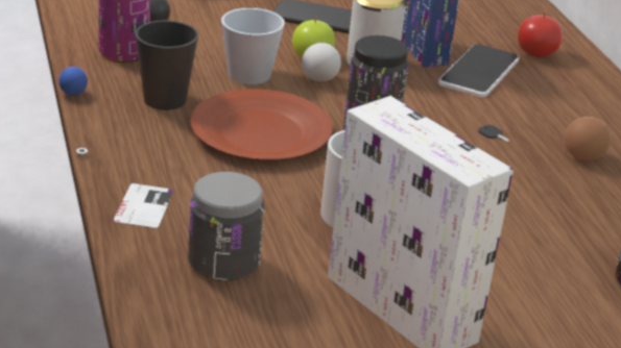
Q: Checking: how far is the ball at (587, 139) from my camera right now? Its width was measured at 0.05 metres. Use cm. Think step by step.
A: Actual size = 5.0 cm (from the question)
Endpoints: (565, 138), (610, 138)
Apparent size = 610 - 565 = 45 px
Focal length ≈ 1280 px
Depth = focal length · actual size / apparent size = 1280 · 5.0 / 45 = 142.2 cm
